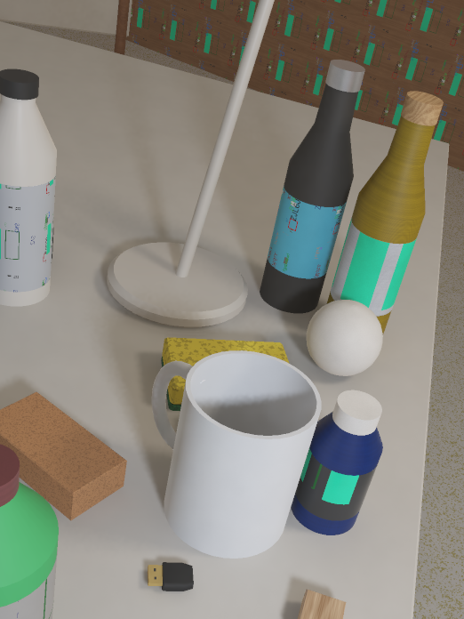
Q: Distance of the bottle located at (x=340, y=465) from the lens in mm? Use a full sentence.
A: The depth of the bottle located at (x=340, y=465) is 517 millimeters.
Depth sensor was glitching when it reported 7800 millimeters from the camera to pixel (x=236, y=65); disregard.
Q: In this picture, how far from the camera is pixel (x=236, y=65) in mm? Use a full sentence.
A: Pixel (x=236, y=65) sits 3787 millimeters from the camera.
